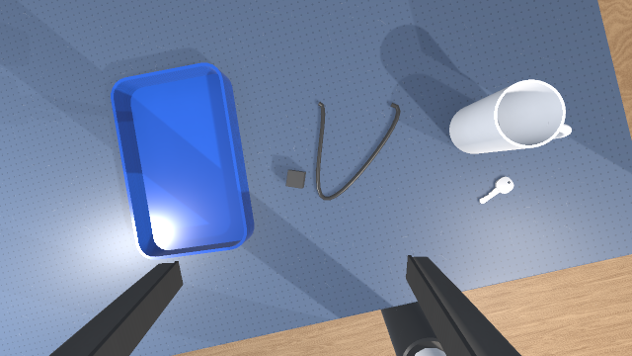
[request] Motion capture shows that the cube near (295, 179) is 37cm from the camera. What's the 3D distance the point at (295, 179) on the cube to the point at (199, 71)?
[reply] Straight-line distance, the point at (295, 179) on the cube to the point at (199, 71): 22.6cm.
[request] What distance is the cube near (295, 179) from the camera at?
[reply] Along the camera's viewing axis, the cube near (295, 179) is 37cm out.
